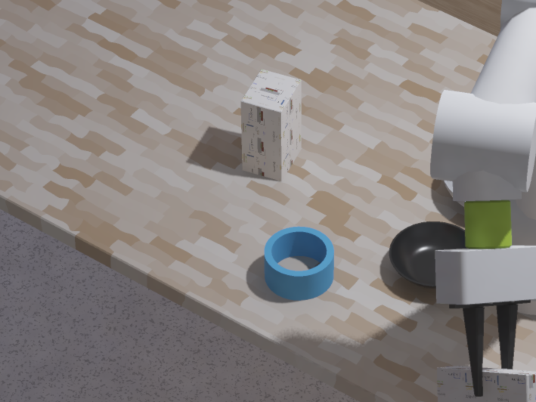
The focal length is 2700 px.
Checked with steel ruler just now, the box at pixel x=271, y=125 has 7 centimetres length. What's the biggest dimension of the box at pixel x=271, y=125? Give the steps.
Real size = 7.0 cm (given)
There's nothing to calculate: the length is 7.0 cm.
